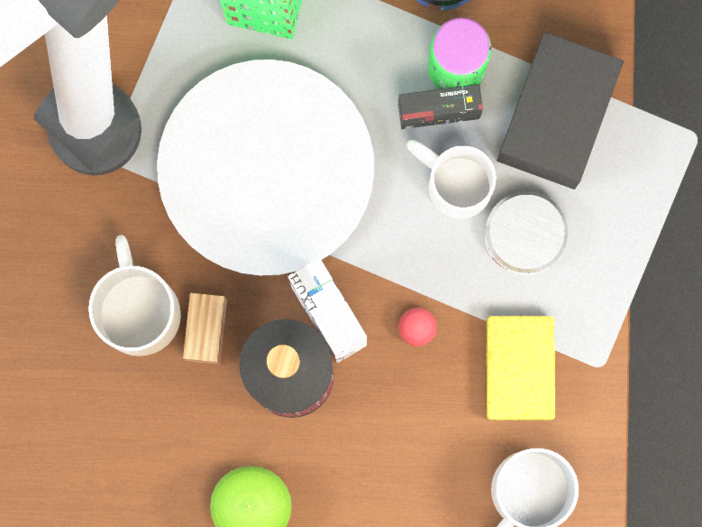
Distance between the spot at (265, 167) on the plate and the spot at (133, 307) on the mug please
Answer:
Approx. 0.2 metres
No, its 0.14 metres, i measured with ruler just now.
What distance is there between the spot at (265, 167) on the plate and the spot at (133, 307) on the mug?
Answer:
0.14 metres
